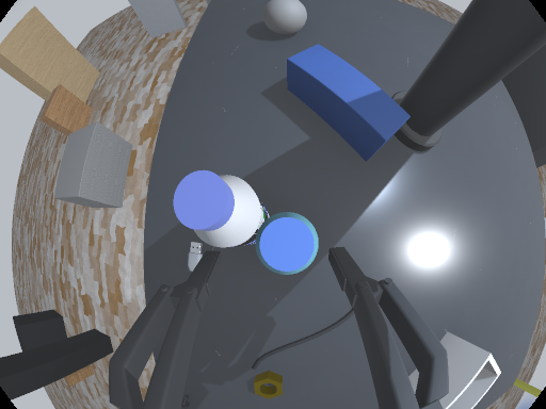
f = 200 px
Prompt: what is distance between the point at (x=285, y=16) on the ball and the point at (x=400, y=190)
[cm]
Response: 29.9

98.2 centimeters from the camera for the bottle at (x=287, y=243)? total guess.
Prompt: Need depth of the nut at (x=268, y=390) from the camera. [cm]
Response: 17.2

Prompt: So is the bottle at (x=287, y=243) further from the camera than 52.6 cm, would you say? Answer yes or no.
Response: No

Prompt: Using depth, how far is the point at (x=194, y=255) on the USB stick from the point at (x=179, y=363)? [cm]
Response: 16.1

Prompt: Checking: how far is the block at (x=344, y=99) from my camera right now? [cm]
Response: 17.5

